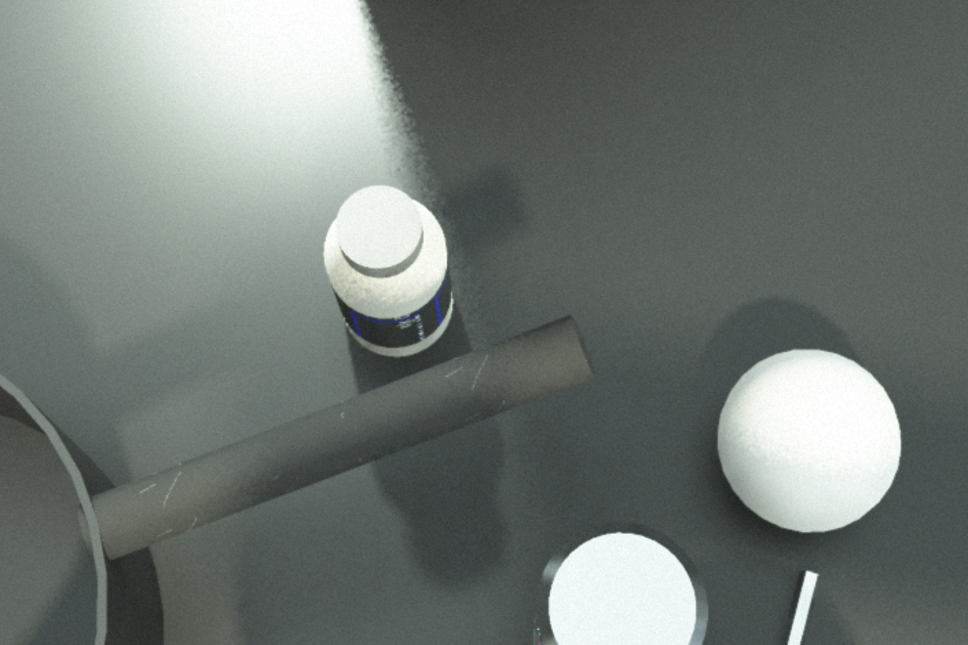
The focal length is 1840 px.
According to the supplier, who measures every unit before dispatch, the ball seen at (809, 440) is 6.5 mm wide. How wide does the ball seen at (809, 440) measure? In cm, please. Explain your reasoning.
6.5 mm can't be right, so I'll go by the picture.
Distance from the camera ≈ 66.2 cm
Edges: (718, 440), (899, 440)
Size in the image = 899 − 718 = 181 px
True size = distance from the camera × size in the image ÷ focal length = 66.2 × 181 ÷ 1840 = 6.5 cm
